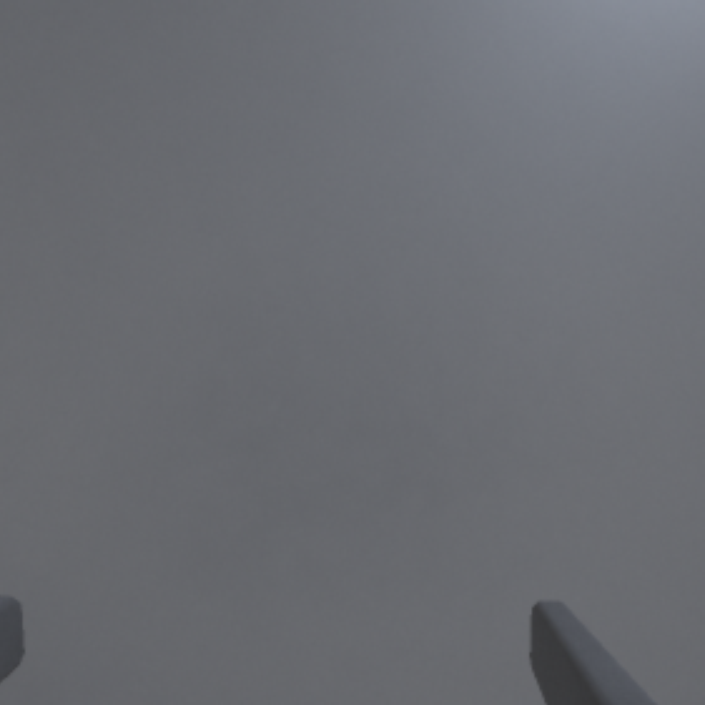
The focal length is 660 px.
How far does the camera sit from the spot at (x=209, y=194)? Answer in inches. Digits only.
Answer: 7.7
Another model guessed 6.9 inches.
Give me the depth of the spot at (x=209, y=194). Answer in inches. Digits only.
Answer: 7.7
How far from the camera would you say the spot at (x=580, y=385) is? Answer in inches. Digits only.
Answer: 7.4
